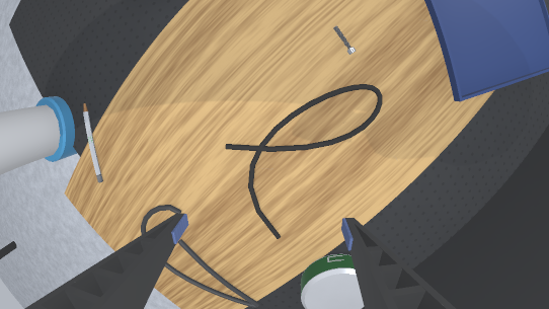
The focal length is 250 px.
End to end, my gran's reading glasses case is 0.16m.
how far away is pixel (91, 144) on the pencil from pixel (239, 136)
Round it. Roughly 0.19m.
